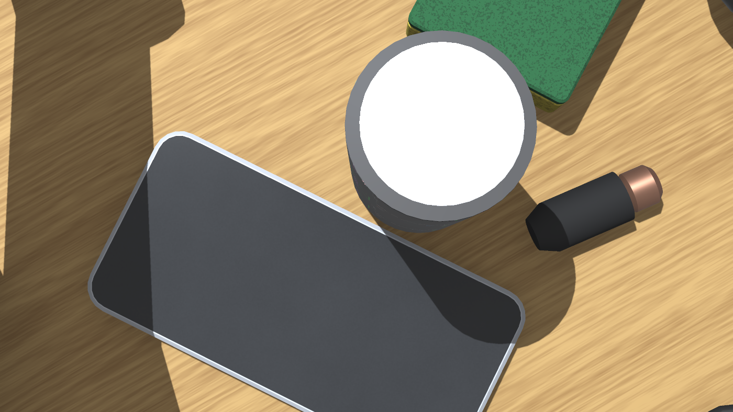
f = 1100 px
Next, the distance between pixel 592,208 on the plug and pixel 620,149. 35 mm
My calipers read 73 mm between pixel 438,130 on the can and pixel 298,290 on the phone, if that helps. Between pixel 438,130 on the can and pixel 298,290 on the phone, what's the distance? 73 mm
